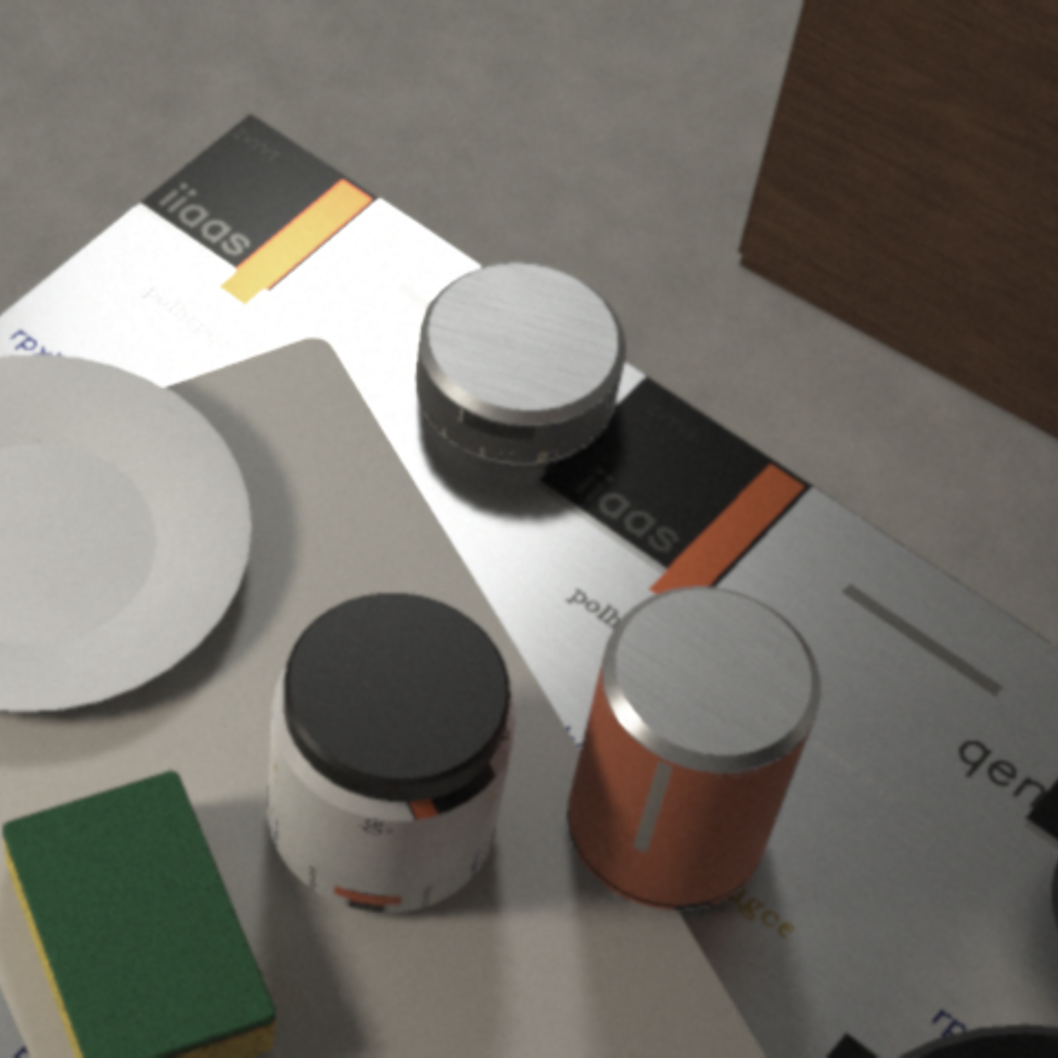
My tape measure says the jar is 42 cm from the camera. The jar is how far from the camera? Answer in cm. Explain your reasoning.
Distance = 42.0 cm, as given
There's nothing to calculate: the depth is 42.0 cm.
